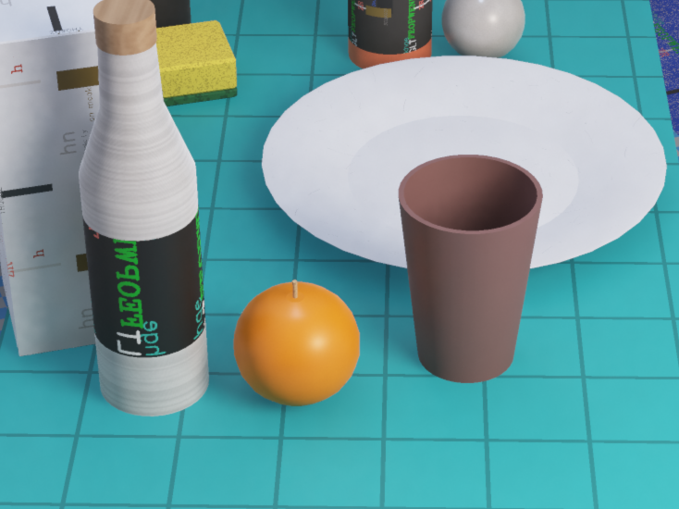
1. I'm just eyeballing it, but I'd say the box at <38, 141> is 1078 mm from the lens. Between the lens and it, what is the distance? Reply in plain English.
1099 mm or so.
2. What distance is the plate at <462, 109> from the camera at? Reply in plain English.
I'd estimate 1375 mm.
